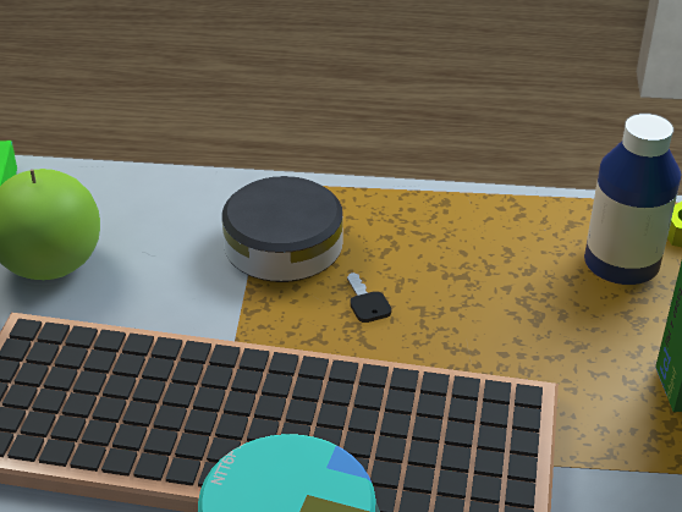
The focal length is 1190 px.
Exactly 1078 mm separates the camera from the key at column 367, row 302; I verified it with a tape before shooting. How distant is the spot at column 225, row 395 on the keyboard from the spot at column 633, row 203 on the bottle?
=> 391 mm
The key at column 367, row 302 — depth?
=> 1078 mm
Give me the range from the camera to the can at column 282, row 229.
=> 1092 mm
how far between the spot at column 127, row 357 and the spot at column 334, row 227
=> 229 mm
